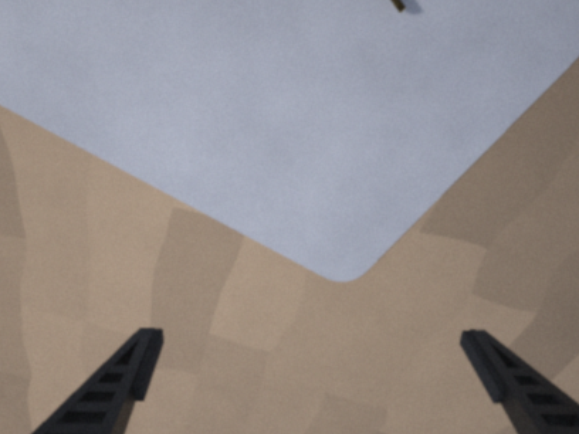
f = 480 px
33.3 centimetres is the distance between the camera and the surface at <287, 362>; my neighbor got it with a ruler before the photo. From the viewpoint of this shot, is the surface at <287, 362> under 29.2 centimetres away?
no

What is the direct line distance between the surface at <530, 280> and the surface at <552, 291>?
roughly 1.7 centimetres

